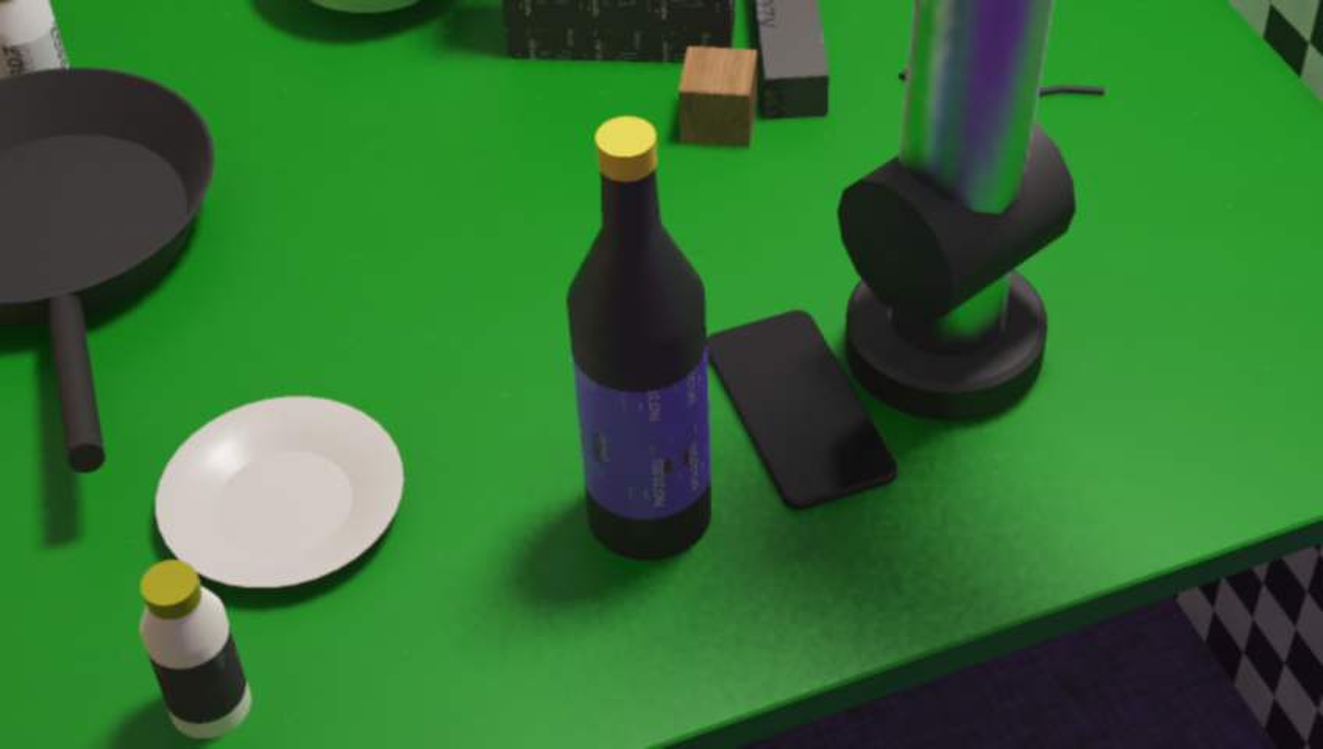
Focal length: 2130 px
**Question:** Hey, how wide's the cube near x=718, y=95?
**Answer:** 5.4cm

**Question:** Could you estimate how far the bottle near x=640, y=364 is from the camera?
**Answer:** 114.5cm

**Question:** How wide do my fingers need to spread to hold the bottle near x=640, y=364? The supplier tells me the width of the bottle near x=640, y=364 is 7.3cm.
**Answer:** 7.3cm

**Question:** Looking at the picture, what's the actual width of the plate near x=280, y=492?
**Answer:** 14.8cm

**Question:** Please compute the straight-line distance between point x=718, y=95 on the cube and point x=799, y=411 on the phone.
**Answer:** 26.9cm

